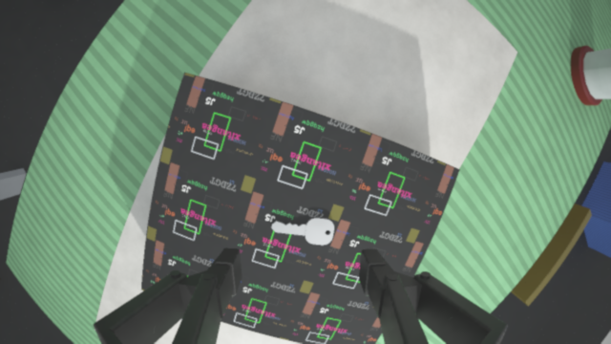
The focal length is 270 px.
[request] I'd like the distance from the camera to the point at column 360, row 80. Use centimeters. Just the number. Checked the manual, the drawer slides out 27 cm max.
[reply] 23.6
